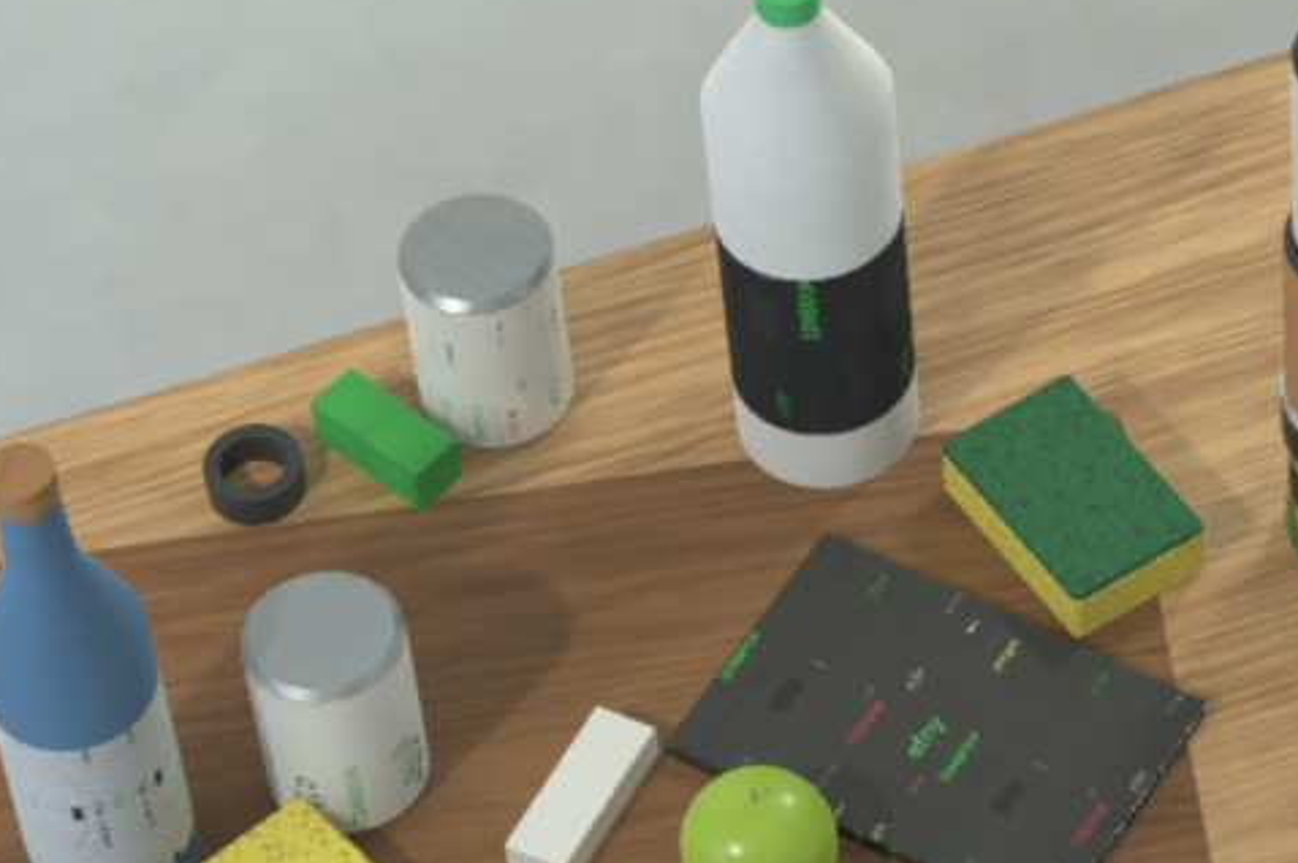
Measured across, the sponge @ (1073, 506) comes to 0.08 m.
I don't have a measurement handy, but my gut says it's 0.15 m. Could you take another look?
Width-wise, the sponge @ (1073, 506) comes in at 0.08 m.
